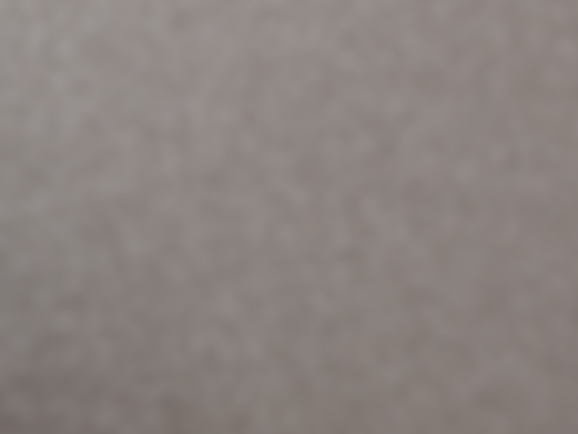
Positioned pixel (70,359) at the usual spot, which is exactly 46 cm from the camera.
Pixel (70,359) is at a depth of 46 cm.
